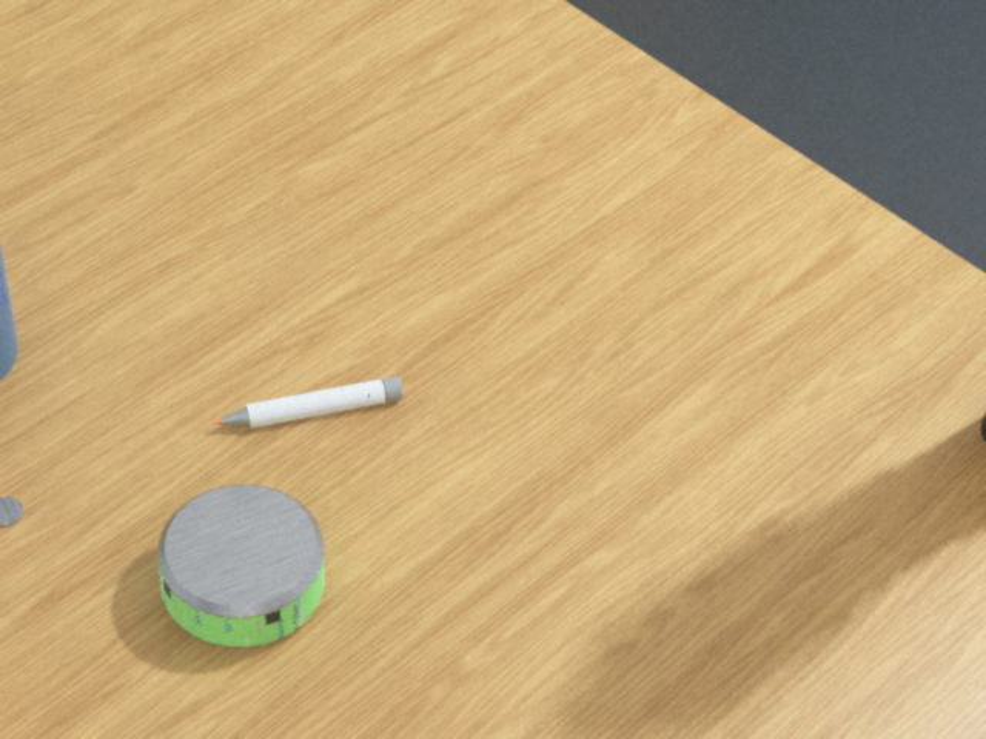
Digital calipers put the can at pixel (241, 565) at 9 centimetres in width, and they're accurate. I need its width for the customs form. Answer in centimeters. From what you told me, 9 centimetres.
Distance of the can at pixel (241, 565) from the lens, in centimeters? 110.7 centimetres from the camera.
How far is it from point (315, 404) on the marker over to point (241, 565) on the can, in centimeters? It comes to 14.7 centimetres.
